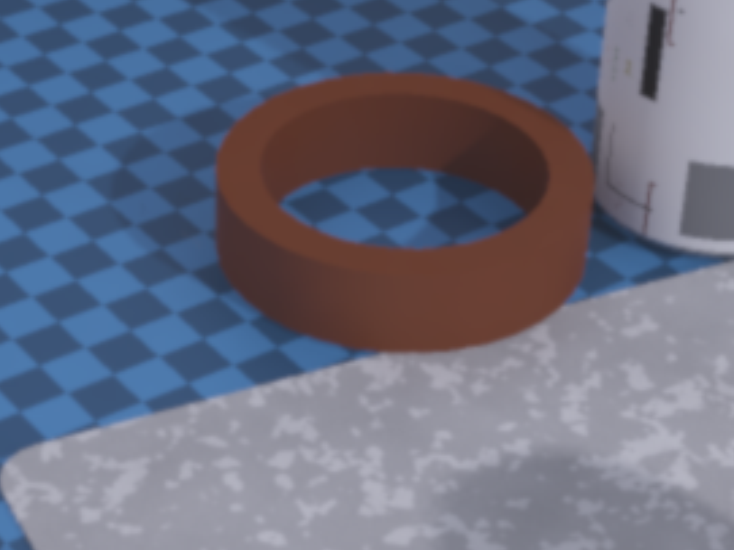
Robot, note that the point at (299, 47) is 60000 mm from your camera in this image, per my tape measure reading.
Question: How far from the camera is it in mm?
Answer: Roughly 729 mm. The 60000 mm figure must have the wrong number or unit.

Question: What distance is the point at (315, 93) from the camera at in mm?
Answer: Roughly 657 mm.

